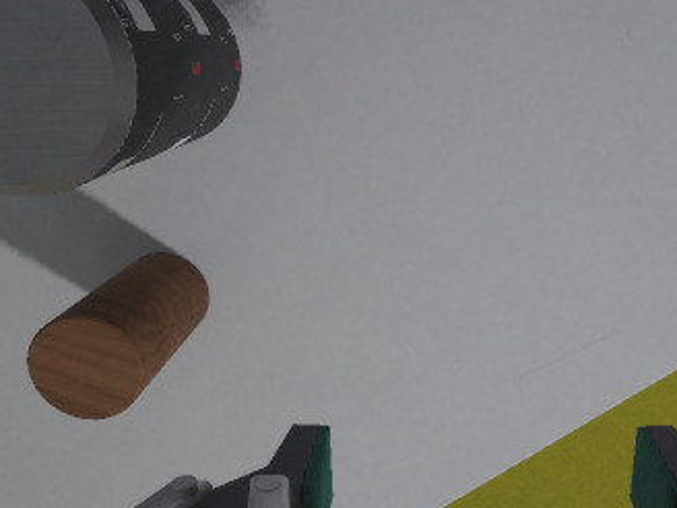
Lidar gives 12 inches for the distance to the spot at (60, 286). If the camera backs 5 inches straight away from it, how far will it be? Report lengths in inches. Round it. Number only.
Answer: 17
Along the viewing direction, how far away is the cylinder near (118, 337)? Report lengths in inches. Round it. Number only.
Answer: 9
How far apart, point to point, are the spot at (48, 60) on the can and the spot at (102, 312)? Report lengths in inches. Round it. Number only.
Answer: 3
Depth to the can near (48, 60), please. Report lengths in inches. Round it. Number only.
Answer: 7
